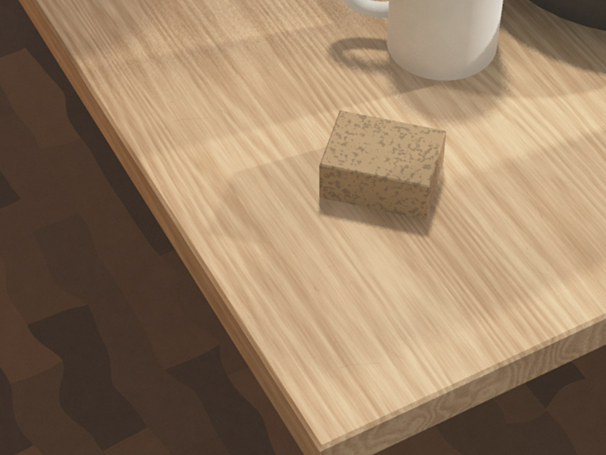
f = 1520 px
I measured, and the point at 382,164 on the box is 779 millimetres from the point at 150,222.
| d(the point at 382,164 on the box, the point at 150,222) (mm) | 779 |
